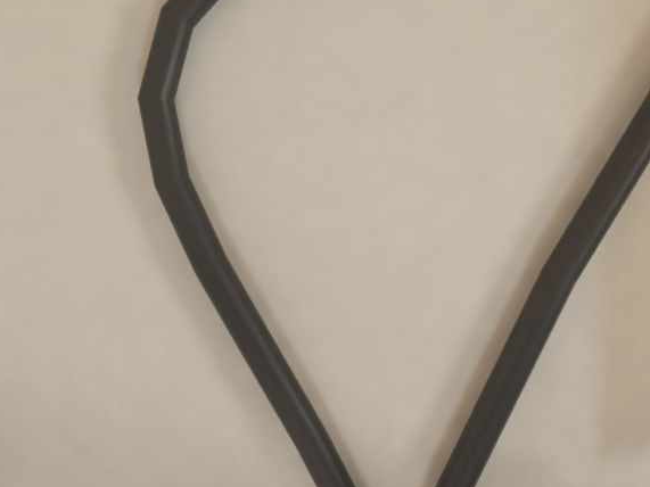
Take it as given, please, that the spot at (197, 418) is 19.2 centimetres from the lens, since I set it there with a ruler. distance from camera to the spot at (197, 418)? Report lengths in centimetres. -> 19.2 centimetres.
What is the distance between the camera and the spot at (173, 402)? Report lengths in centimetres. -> About 19.1 centimetres.
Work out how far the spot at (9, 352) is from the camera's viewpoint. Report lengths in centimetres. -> About 18.9 centimetres.
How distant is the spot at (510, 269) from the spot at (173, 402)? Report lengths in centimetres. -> About 8.1 centimetres.
